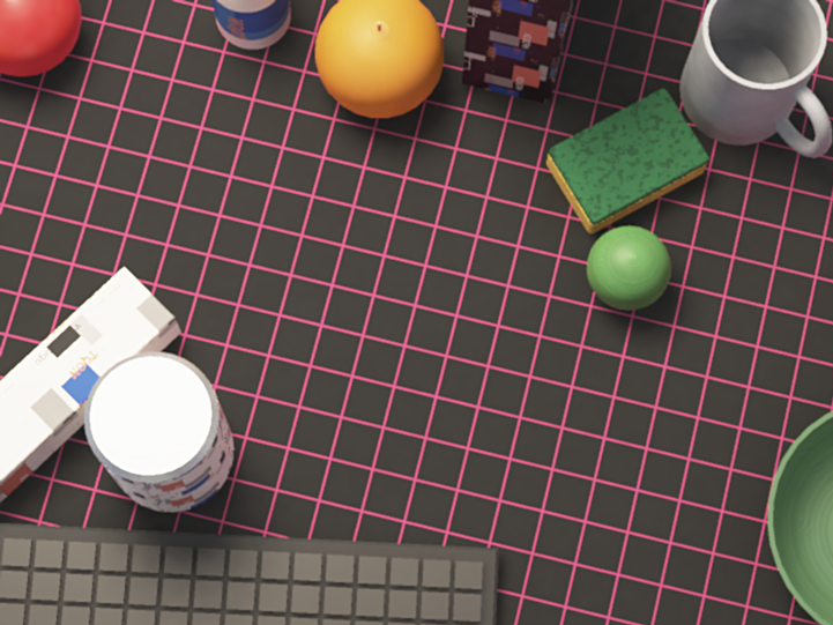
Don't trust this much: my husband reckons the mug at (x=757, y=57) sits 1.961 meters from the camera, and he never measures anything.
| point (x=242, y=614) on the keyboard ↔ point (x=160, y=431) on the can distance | 0.137 meters |
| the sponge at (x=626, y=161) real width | 0.058 meters |
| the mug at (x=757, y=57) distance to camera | 1.259 meters |
